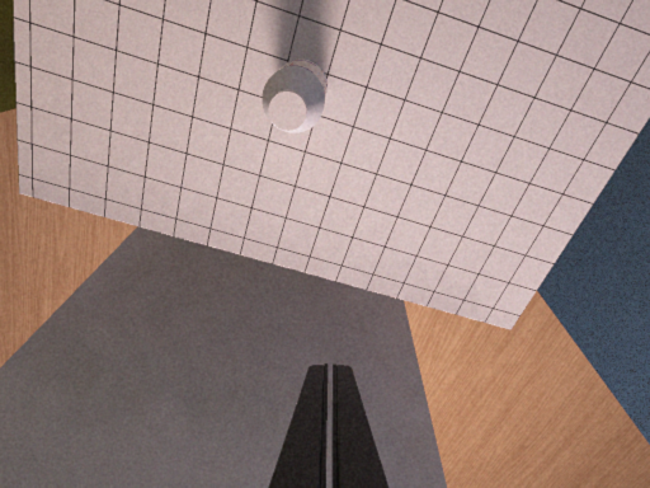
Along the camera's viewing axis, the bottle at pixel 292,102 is 334 mm out.
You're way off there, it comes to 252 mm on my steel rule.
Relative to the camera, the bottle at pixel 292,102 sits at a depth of 252 mm.
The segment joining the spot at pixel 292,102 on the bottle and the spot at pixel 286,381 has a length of 434 mm.
